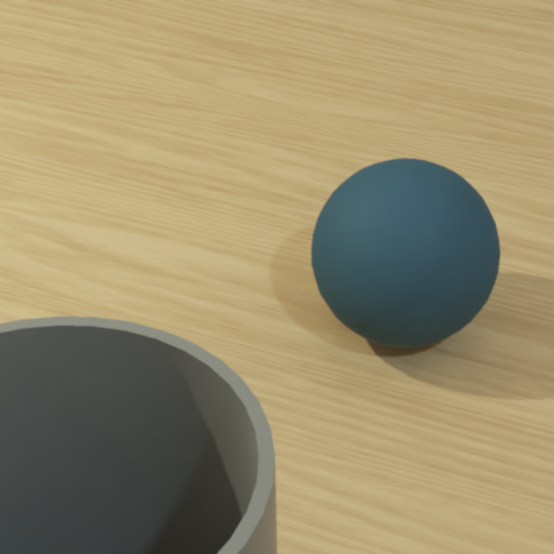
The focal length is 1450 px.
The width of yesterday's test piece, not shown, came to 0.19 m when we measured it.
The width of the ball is 0.06 m.
